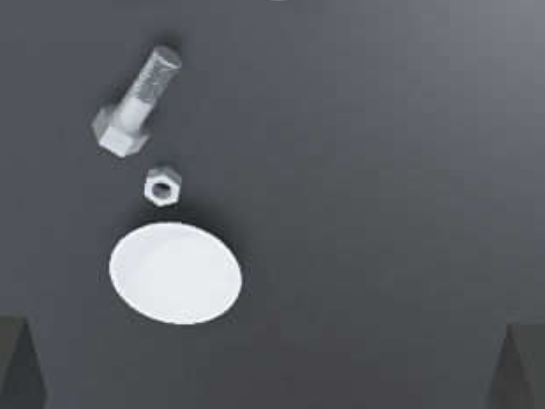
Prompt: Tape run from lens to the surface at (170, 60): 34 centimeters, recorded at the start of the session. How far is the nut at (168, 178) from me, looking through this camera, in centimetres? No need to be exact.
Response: 38 centimeters from the camera.

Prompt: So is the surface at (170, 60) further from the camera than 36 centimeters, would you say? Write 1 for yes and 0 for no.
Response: 0

